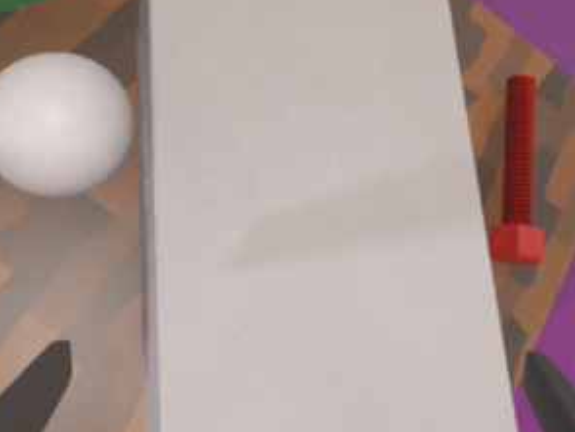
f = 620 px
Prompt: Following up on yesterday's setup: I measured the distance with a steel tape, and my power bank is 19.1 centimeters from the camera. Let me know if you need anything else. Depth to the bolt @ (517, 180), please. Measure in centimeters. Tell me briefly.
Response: Its depth is about 23.6 centimeters.

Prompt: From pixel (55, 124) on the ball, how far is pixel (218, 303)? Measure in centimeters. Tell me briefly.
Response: I get 6.8 centimeters.

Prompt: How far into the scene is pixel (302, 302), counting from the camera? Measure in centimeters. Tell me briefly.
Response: It's roughly 14.8 centimeters from the lens.

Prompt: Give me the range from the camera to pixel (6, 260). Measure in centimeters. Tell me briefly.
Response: Pixel (6, 260) sits about 19.9 centimeters away.

